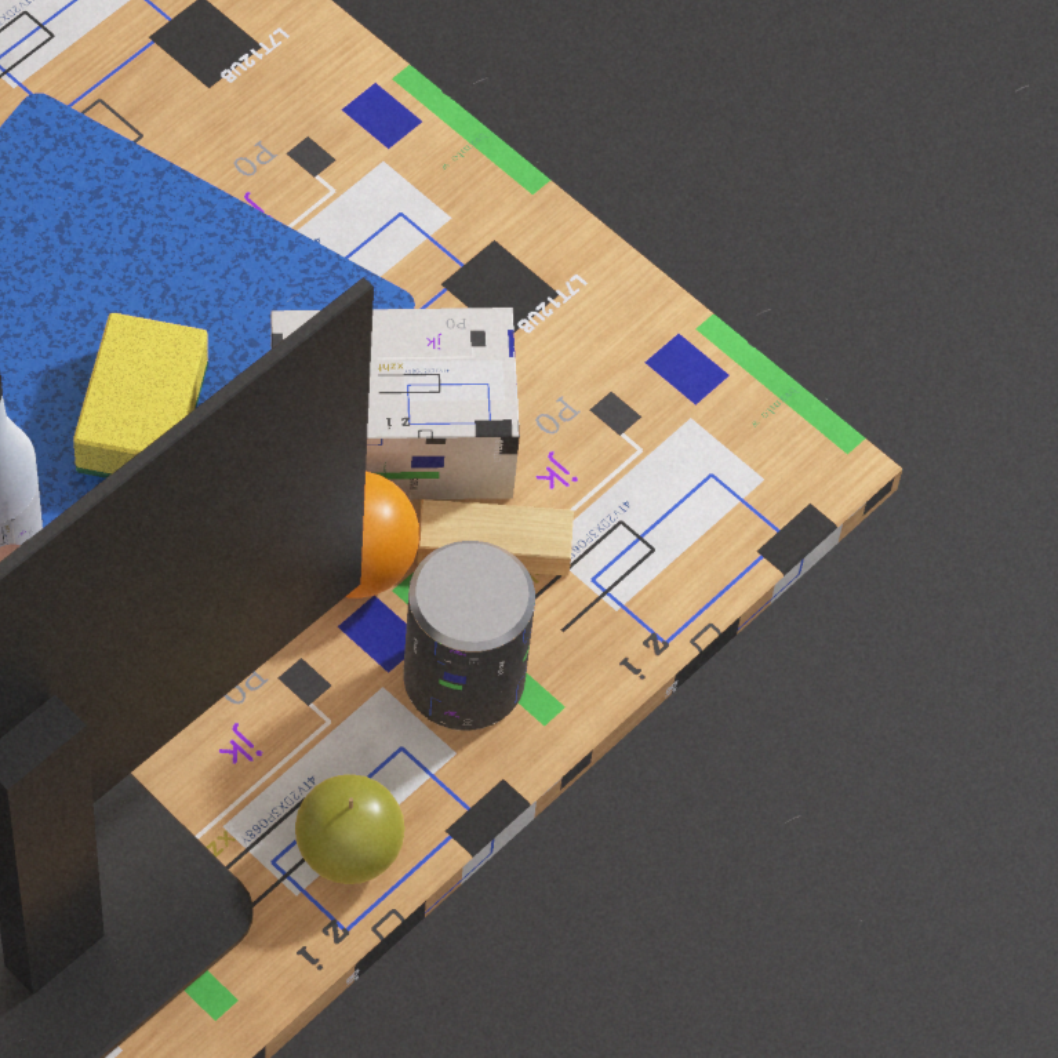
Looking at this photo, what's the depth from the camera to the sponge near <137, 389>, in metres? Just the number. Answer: 2.46
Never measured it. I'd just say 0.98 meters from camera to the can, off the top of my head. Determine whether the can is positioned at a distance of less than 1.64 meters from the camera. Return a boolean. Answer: False
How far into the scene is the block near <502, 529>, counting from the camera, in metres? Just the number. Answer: 2.43
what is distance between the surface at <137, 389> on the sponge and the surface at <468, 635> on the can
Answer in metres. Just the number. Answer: 0.3
